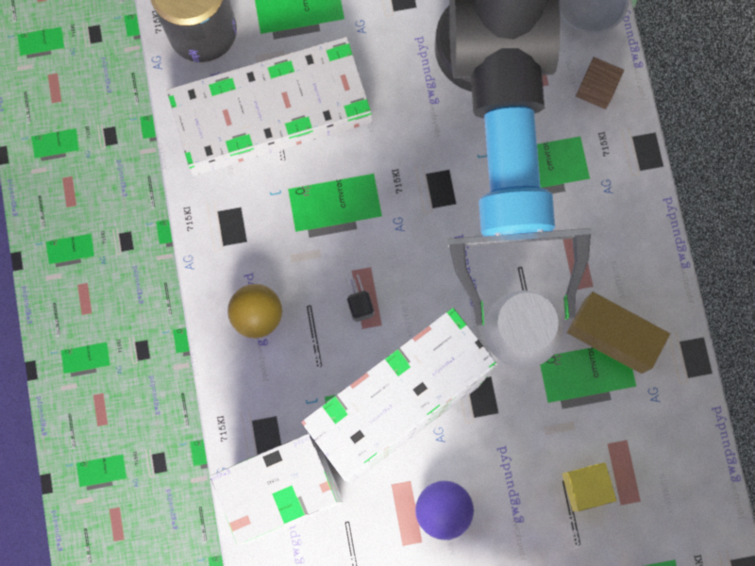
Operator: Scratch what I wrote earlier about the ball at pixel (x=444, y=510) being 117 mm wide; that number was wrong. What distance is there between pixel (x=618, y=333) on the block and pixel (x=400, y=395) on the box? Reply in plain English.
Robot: 279 mm
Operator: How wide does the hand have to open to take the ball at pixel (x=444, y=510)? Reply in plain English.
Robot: roughly 55 mm
